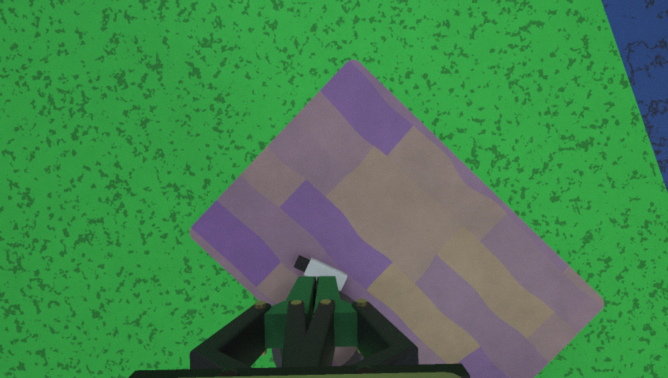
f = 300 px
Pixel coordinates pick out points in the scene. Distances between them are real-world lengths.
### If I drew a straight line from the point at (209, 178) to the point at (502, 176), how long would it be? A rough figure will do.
about 29 cm

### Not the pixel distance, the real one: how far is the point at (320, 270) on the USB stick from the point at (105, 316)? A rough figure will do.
about 22 cm

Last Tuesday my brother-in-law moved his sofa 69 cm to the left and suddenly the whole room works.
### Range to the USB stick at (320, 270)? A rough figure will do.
about 29 cm

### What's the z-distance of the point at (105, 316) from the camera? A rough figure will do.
about 30 cm

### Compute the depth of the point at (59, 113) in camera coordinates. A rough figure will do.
about 29 cm

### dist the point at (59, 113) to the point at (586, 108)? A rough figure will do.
about 52 cm

